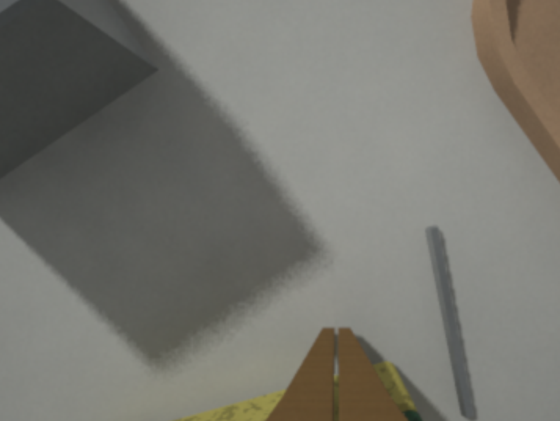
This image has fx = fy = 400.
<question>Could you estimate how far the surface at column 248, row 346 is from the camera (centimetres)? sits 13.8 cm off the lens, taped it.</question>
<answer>13.8 cm</answer>
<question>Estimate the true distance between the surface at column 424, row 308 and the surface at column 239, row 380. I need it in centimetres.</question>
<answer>6.9 cm</answer>
